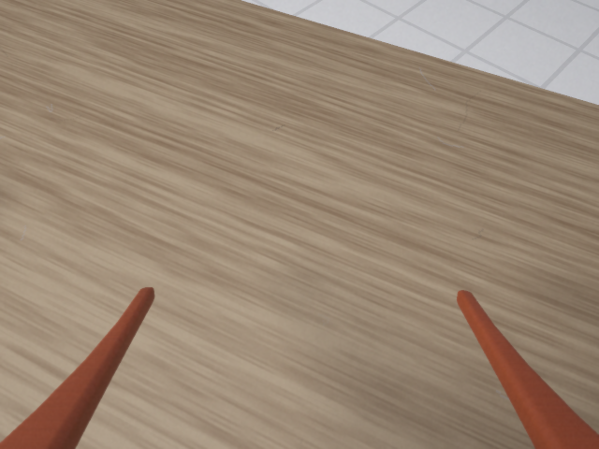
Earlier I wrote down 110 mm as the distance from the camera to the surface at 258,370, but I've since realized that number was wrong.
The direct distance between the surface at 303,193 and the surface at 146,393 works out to 94 mm.
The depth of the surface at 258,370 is 159 mm.
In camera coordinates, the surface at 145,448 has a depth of 145 mm.
